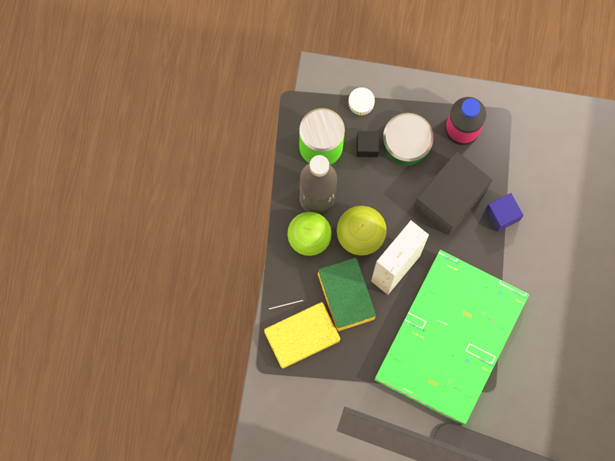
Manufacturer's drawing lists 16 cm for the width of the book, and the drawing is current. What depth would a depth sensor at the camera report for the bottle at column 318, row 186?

241 cm

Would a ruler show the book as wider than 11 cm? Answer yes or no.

yes

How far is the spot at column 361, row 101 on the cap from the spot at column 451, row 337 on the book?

42 cm

